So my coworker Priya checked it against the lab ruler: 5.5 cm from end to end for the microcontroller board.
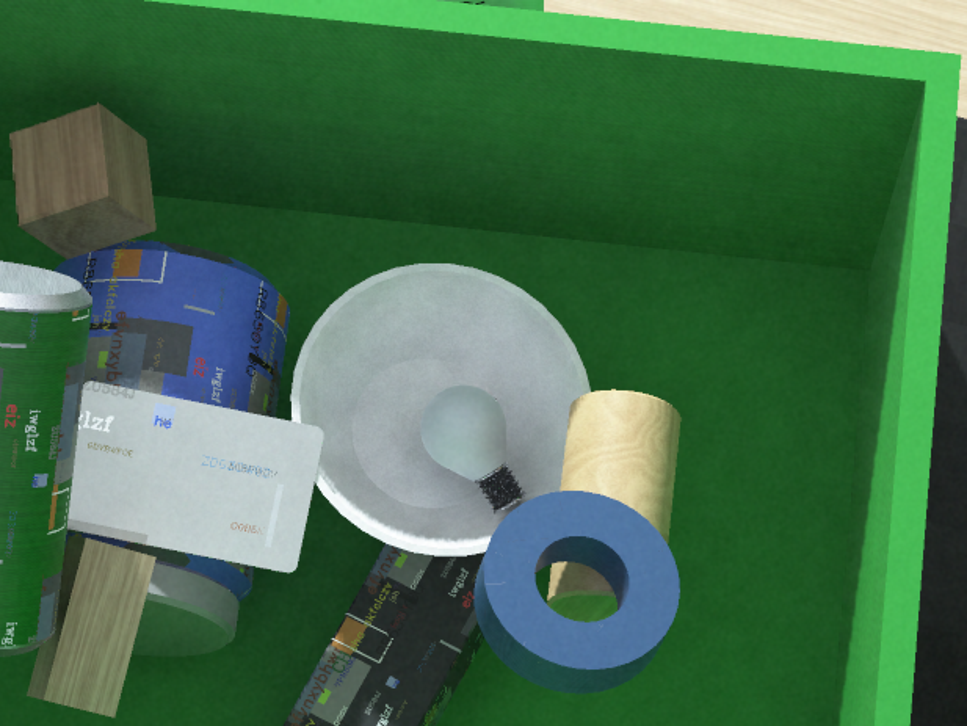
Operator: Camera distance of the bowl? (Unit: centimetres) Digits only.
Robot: 119.2
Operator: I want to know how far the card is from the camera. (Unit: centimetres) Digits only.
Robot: 114
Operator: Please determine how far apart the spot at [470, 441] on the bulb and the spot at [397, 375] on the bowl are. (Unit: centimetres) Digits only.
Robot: 5.3
